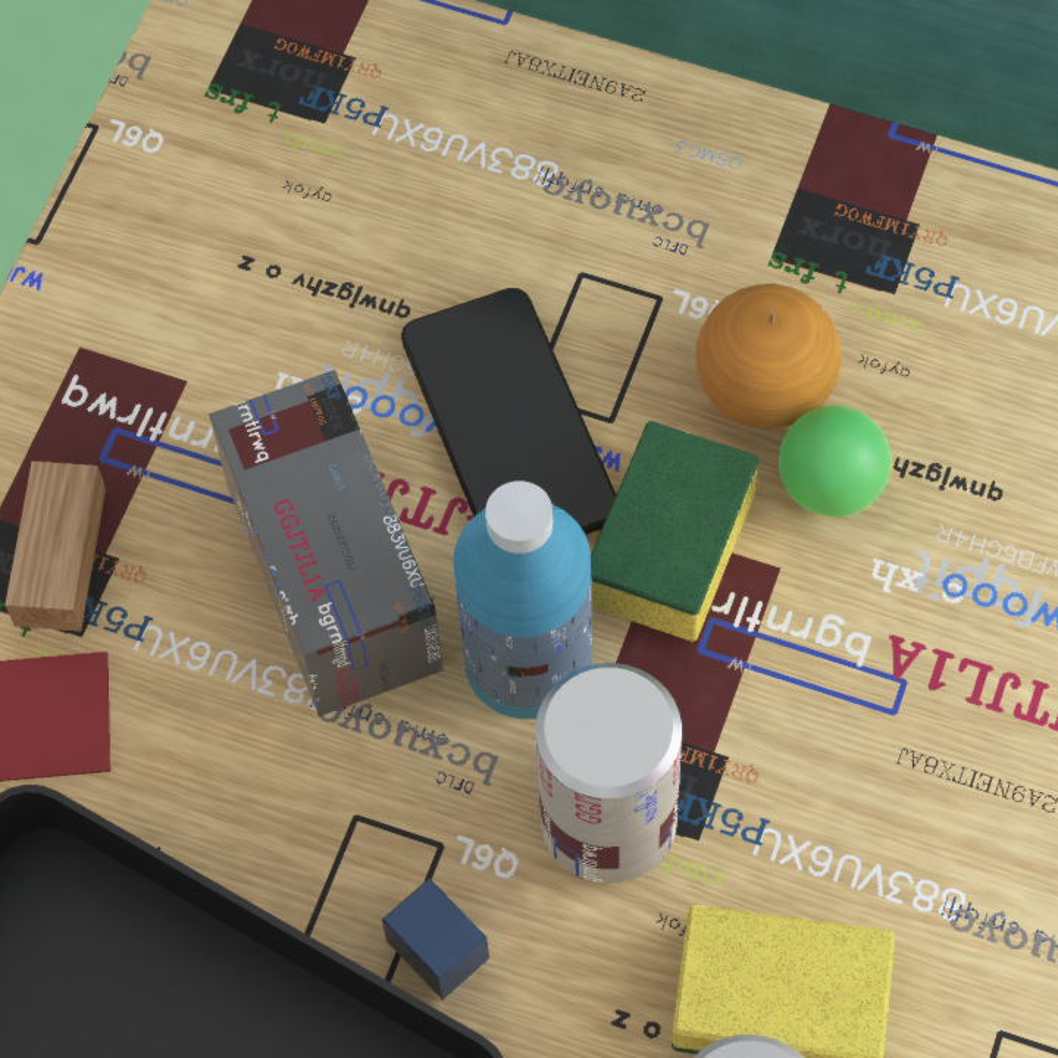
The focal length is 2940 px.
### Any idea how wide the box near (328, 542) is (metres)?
0.07 m

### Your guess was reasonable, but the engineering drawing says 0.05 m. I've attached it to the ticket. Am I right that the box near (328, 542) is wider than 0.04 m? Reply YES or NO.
YES

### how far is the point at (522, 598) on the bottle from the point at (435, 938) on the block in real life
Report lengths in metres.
0.12 m

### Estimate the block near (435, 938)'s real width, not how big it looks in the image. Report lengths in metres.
0.03 m

